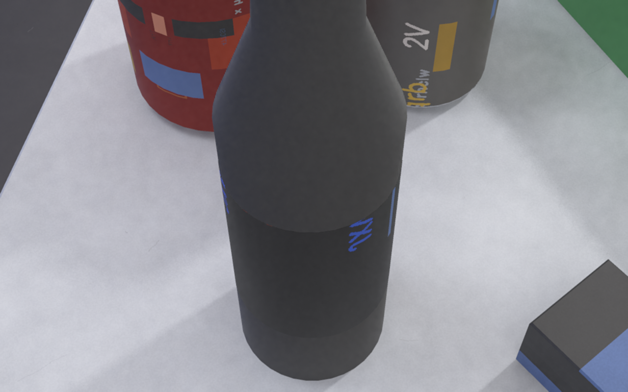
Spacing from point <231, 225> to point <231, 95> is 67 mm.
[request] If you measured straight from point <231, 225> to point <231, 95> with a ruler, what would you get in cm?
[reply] 6.7cm
